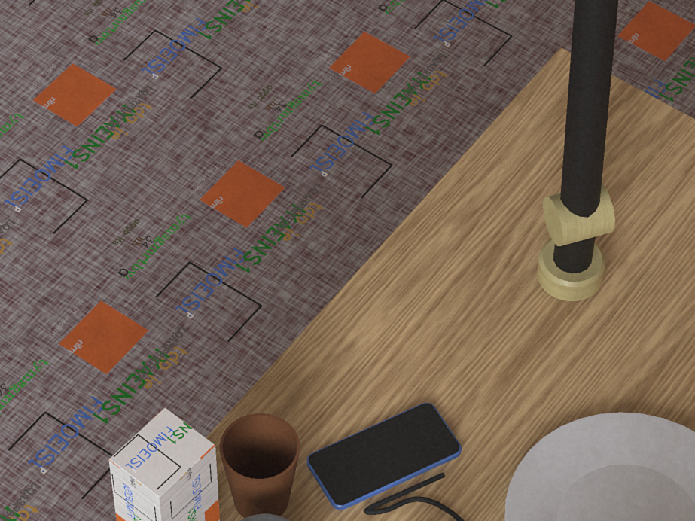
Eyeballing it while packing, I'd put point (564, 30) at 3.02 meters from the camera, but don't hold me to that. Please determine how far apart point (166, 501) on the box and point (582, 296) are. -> 0.59 meters.
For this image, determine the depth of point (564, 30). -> 3.87 meters.
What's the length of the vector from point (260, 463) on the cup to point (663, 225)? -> 0.56 meters.
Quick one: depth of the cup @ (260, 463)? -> 2.53 meters.
